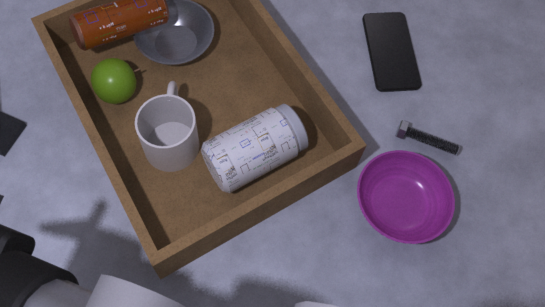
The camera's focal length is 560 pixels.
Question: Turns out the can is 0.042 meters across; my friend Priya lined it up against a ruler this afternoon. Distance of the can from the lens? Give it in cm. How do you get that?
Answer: Physical span = 4.2 cm (as stated)
Opposite edges: (114, 1), (125, 36)
Span in the image = √((125 − 114)² + (36 − 1)²) = 37 px
Distance = focal length × physical span ÷ span in the image = 560 × 4.2 ÷ 37 = 63.6 cm
